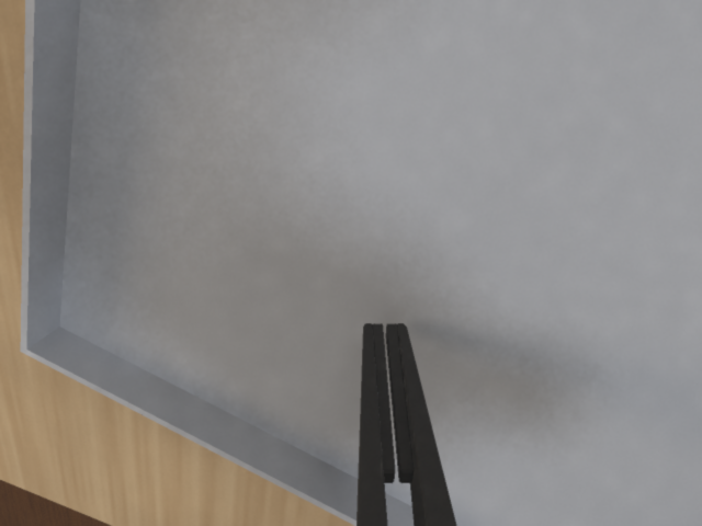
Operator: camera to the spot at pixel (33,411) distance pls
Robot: ~0.19 m
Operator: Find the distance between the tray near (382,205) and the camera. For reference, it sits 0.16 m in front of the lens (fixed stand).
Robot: 0.16 m
